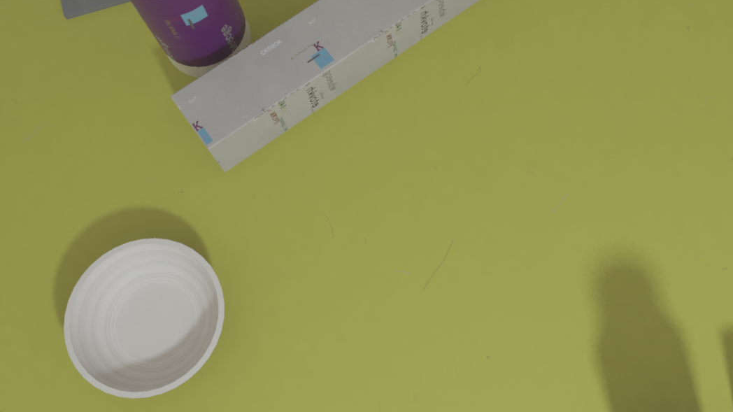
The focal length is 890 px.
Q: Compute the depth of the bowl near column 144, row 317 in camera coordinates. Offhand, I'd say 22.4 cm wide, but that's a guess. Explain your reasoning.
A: Actual span ≈ 8.1 cm
Edges: (86, 271), (201, 365)
Apparent span = √((201 - 86)² + (365 - 271)²) = 149 px
Depth = focal length × actual span / apparent span = 890 × 8.1 / 149 = 48.4 cm
